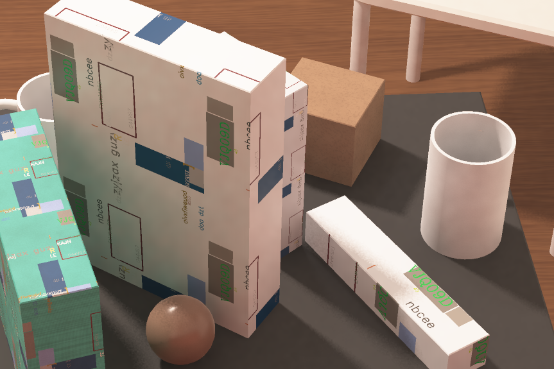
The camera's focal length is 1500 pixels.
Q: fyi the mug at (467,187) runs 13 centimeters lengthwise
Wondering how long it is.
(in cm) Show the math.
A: Real size ≈ 13.0 cm, as given
There's nothing to calculate: the length is 13.0 cm.
